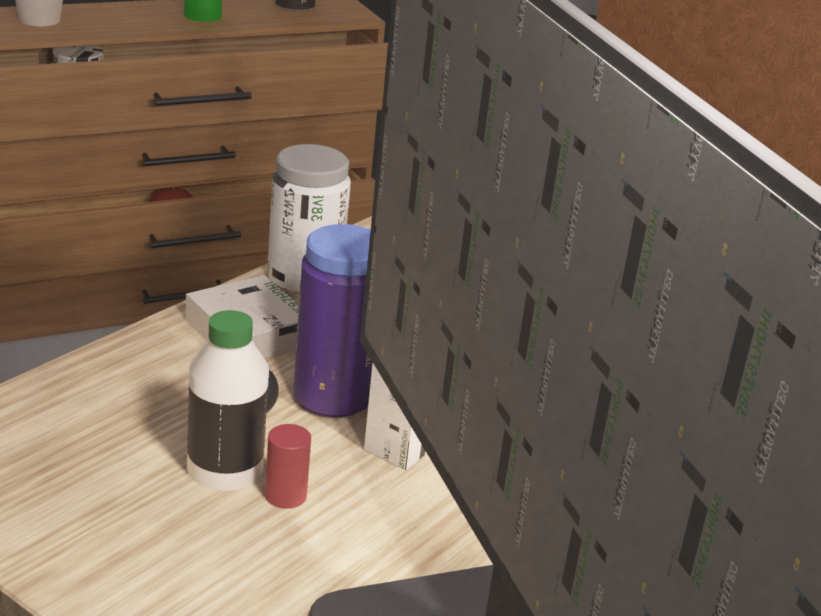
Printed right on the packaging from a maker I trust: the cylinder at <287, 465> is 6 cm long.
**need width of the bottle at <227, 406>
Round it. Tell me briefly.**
5 cm wide.

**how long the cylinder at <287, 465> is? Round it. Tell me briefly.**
6 cm.

